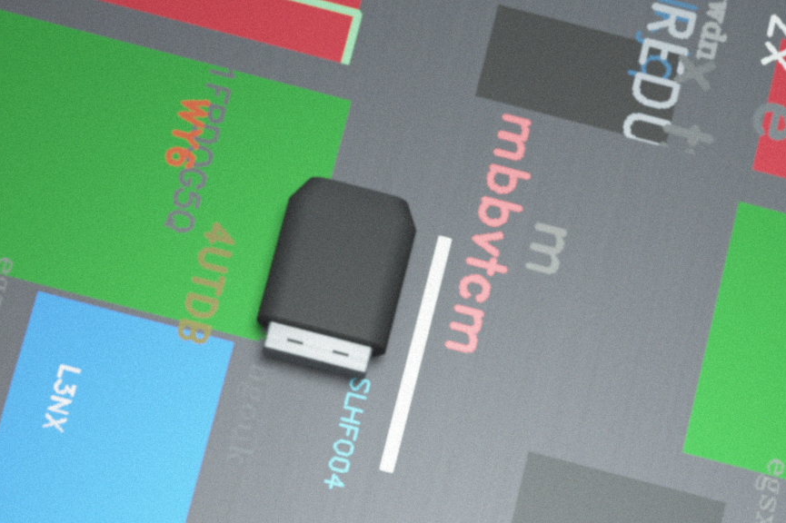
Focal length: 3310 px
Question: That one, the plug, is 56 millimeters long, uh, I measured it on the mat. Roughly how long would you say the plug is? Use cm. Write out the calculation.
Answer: Real span: about 5.6 cm (your figure)
There's nothing to calculate: the length is 5.6 cm.
